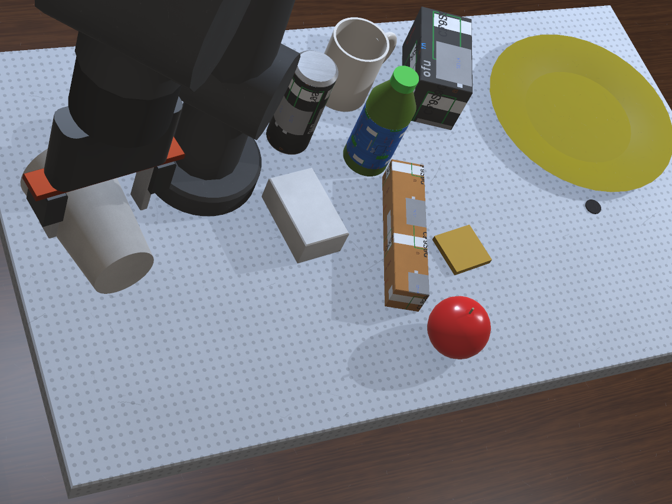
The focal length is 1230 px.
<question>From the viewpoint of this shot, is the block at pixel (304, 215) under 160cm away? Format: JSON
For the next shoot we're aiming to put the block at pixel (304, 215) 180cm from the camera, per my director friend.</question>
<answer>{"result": true}</answer>
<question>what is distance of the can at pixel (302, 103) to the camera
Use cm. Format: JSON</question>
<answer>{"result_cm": 139}</answer>
